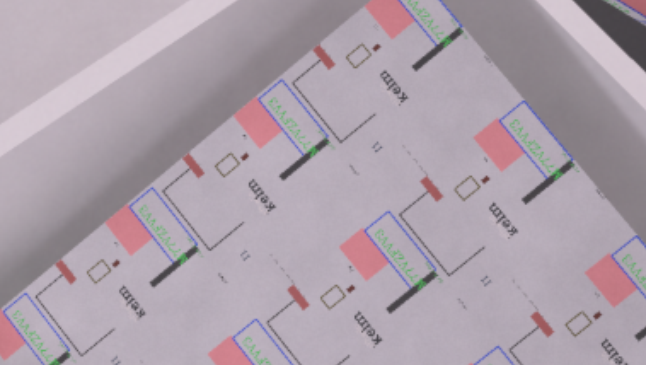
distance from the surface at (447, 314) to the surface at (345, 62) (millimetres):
100
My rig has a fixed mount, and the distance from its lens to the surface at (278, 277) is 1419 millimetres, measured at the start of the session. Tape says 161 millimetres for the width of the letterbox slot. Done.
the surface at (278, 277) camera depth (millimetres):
1419
